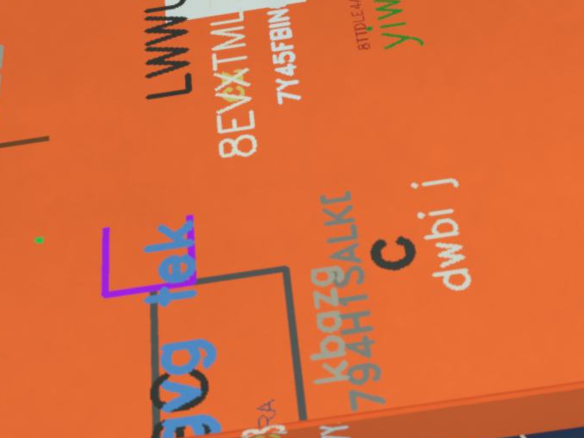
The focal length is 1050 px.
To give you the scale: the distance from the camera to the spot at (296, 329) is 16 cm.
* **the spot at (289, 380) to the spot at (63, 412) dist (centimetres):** 3.4
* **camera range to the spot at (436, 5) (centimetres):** 19.7
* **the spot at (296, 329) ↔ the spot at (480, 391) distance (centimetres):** 2.9
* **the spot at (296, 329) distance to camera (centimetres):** 16
